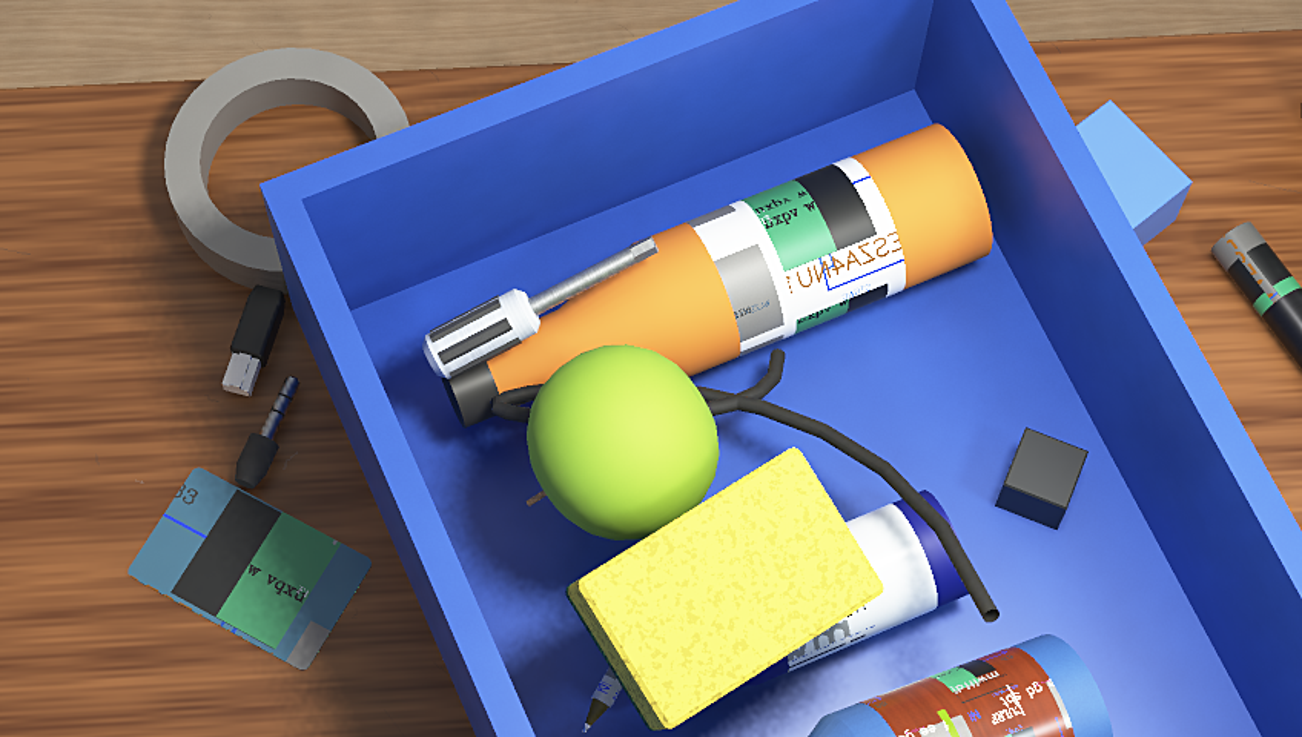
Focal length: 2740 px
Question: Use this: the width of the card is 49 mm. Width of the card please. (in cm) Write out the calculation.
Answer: True span = 4.9 cm (your figure)
So the width is 4.9 cm.
